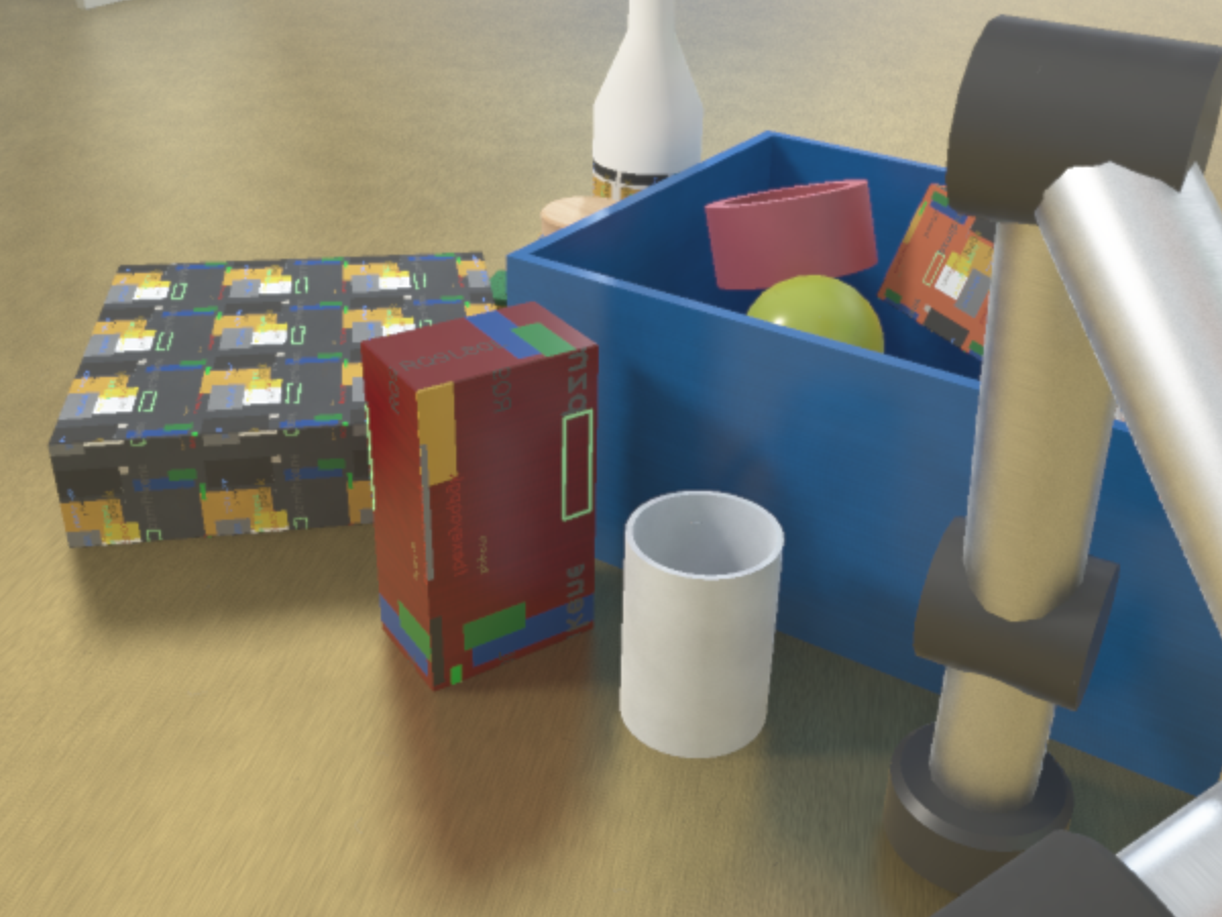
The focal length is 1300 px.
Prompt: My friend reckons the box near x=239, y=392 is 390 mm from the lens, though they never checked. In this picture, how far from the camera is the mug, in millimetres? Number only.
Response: 567

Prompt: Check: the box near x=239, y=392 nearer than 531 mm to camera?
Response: No

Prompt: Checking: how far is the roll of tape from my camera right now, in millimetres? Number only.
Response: 735

